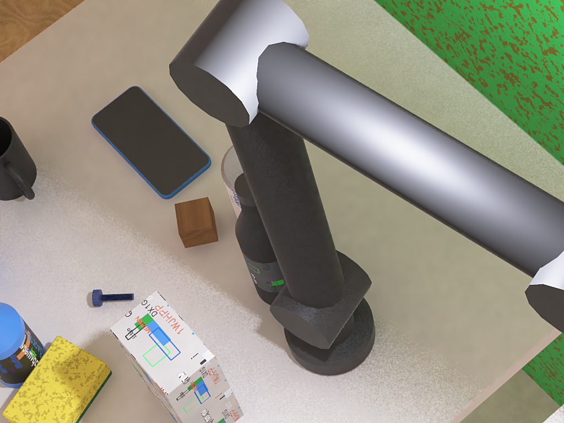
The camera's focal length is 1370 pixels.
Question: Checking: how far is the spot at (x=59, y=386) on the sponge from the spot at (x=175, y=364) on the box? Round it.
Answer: 22 cm

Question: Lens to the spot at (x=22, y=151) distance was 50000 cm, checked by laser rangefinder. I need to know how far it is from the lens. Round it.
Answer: About 160 cm, going by the photo. Is 50000 cm a typo?

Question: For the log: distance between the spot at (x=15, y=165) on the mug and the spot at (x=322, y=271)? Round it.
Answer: 46 cm

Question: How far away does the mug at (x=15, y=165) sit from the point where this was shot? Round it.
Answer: 159 cm

